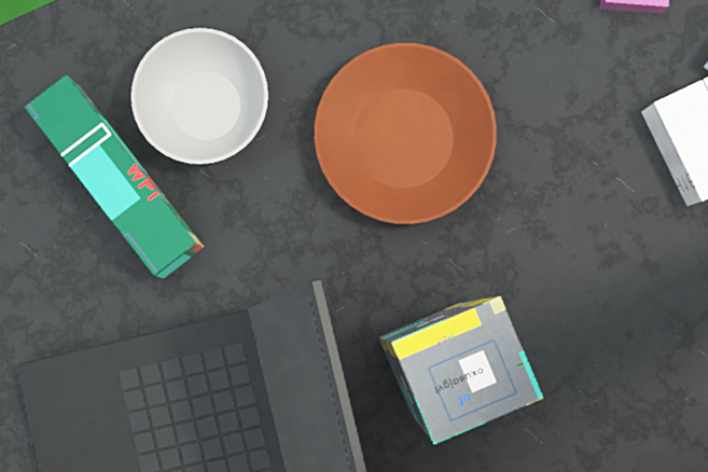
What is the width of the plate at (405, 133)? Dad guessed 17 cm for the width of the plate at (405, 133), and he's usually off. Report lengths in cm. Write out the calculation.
Distance from the camera ≈ 69.2 cm
Edge pixels: (315, 133), (496, 133)
Size in the image = 496 - 315 = 181 px
Focal length ≈ 790 px
True size = distance from the camera · size in the image / focal length = 69.2 · 181 / 790 = 15.9 cm
